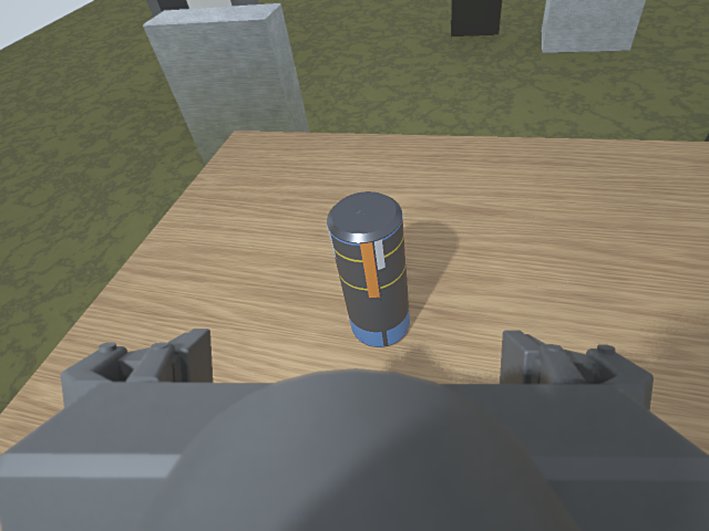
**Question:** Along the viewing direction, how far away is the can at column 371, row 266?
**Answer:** 30.3 cm

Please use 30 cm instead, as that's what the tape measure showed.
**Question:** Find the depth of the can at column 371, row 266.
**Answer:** 30 cm

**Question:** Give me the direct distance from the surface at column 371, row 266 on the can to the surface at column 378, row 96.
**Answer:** 237.4 cm

